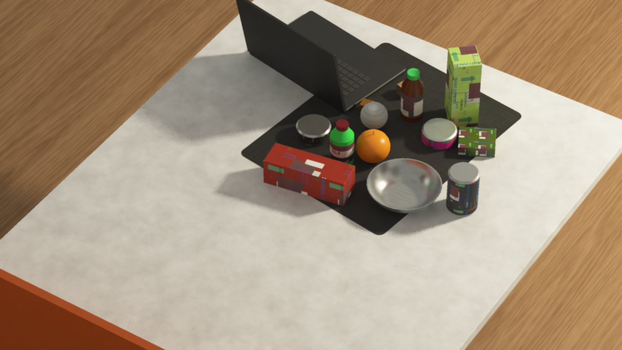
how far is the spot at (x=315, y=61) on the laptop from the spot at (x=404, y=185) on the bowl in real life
38 cm

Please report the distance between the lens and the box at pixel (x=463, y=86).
The box at pixel (x=463, y=86) sits about 526 cm away.

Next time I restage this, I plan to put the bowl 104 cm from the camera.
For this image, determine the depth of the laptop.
Depth: 530 cm.

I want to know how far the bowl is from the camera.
519 cm.

